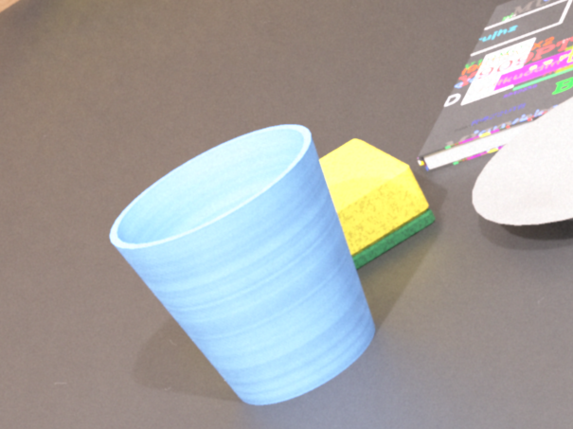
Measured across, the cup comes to 7.6 centimetres.
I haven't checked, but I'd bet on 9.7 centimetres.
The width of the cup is 7.6 centimetres.
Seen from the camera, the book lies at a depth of 104.3 centimetres.
